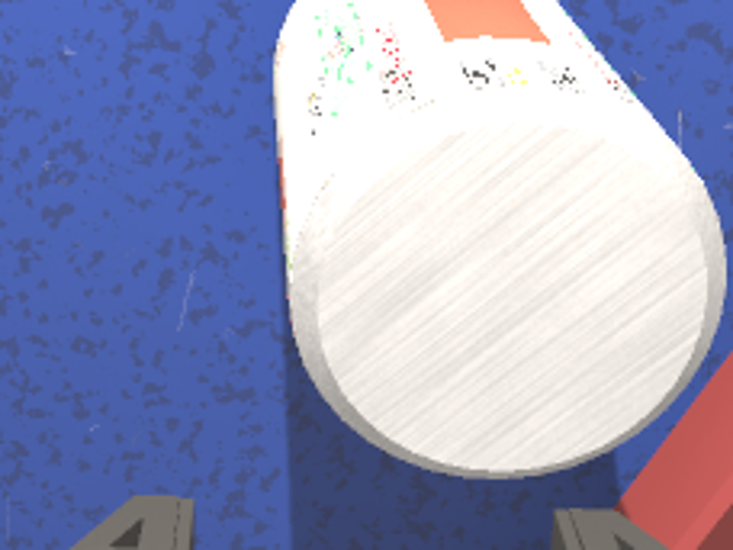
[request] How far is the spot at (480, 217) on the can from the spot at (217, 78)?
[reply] ~13 cm.
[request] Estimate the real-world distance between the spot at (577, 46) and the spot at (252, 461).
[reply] ~16.6 cm.
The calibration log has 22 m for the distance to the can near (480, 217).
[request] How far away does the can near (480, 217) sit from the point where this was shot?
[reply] I think there's been a mix-up: it looks like 21.6 cm, not 22 m.
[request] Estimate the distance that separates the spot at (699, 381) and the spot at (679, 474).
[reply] ~2.4 cm.
